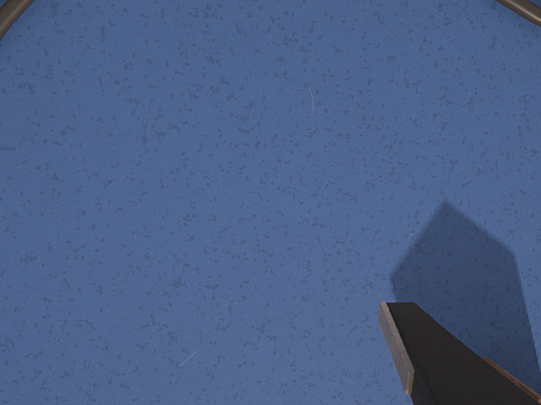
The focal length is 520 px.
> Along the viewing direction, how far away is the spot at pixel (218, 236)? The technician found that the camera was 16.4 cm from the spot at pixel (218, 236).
16.4 cm
